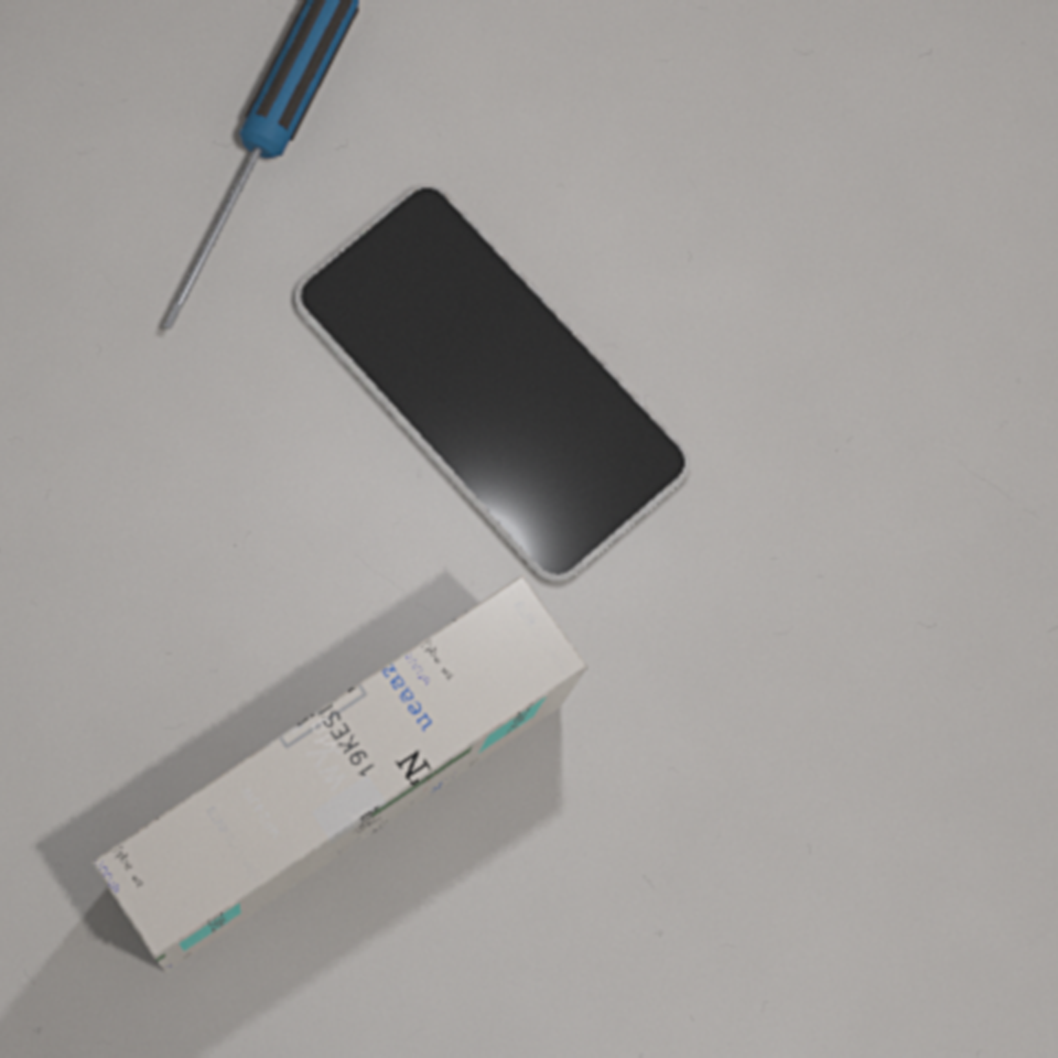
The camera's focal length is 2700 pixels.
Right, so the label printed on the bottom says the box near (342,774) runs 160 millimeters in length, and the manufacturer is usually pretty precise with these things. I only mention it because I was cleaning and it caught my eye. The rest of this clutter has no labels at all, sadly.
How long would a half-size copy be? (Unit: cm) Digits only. 8
